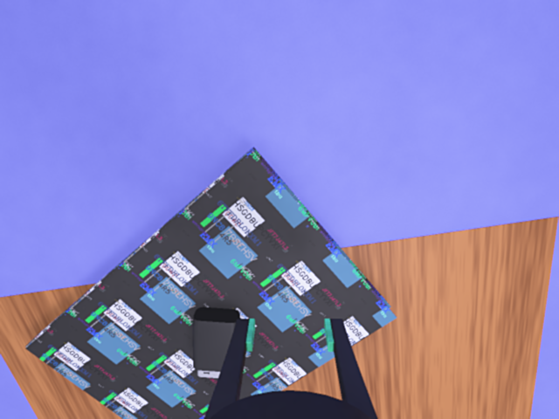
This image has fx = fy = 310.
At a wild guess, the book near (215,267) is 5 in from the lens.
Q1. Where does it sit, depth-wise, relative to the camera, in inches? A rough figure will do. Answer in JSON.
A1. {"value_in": 7}

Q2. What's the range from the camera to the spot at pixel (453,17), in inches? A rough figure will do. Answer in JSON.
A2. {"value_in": 6}

